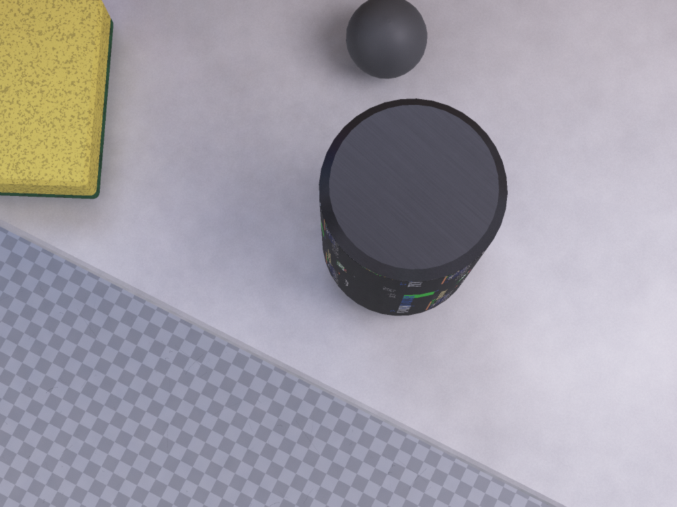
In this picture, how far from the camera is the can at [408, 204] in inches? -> About 16 inches from the camera.
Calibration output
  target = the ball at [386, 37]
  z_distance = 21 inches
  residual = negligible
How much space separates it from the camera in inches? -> 21 inches.
